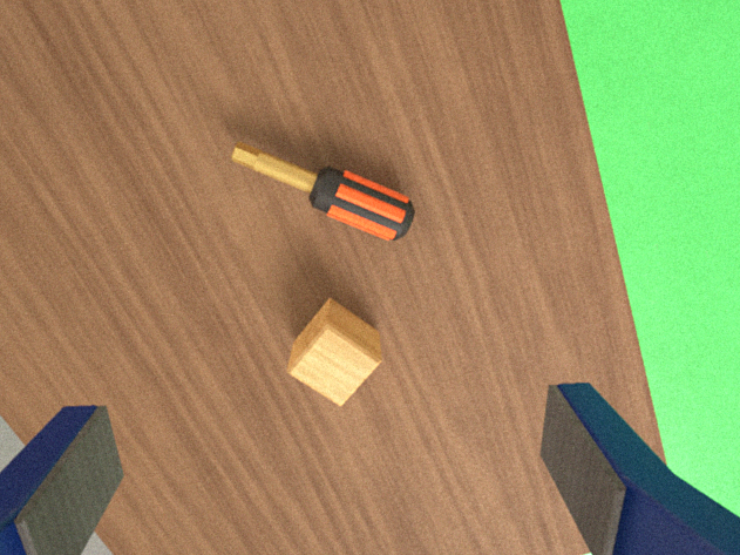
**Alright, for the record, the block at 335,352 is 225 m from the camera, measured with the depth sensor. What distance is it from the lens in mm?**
Roughly 225 millimetres. The 225 m figure must have the wrong number or unit.

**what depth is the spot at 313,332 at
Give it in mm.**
231 millimetres

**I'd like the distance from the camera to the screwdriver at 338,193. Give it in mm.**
209 millimetres

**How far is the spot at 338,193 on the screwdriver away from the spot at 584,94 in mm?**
112 millimetres

